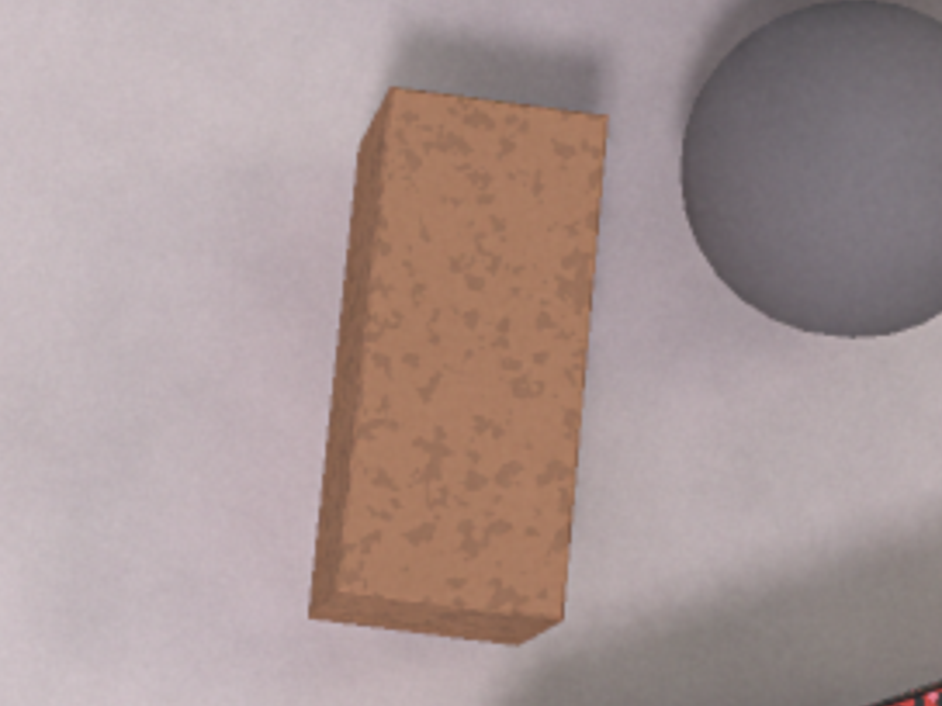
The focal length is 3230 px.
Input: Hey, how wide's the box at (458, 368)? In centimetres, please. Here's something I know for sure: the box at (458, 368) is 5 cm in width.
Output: 5 cm
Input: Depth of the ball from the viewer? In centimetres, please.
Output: roughly 63 cm
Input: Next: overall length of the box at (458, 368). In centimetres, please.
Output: roughly 11 cm
